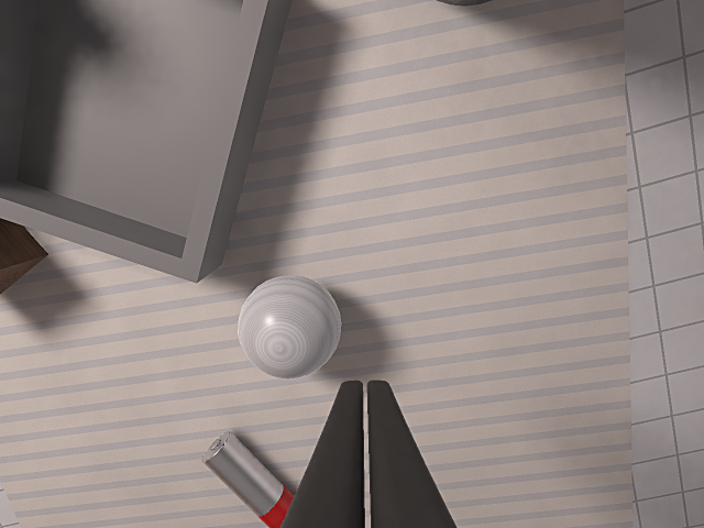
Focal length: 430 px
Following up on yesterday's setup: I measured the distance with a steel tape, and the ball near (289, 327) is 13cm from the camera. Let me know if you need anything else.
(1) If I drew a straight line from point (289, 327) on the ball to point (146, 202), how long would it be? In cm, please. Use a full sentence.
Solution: The direct distance between point (289, 327) on the ball and point (146, 202) works out to 7cm.
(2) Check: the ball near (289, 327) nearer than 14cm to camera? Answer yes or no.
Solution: Yes.
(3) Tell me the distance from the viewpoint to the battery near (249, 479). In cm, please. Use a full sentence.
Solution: The camera sees the battery near (249, 479) at a depth of 17cm.
